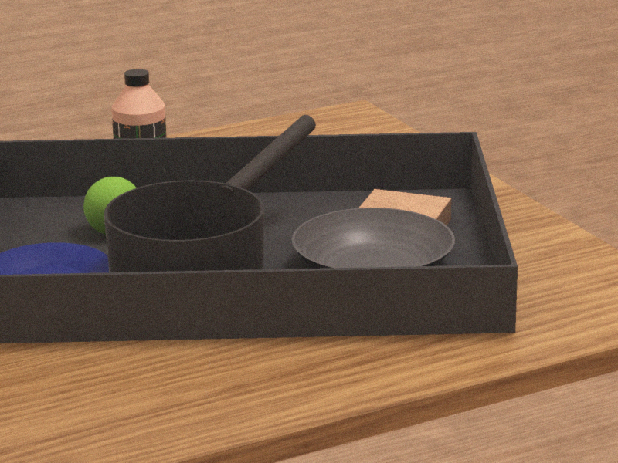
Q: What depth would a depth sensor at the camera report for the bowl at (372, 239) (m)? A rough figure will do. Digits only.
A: 2.1
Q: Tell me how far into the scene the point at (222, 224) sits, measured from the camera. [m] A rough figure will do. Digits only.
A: 2.1
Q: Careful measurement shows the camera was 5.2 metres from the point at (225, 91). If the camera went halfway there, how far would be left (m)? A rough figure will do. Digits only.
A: 2.6
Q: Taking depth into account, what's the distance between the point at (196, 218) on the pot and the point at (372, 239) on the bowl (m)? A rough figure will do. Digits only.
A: 0.2
